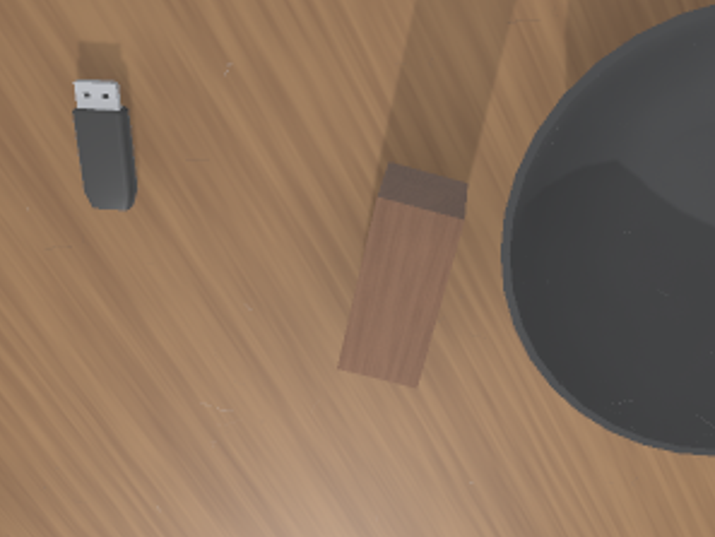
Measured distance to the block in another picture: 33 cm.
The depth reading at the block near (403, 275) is 33 cm.
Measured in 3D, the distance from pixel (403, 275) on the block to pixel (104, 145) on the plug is 11 cm.
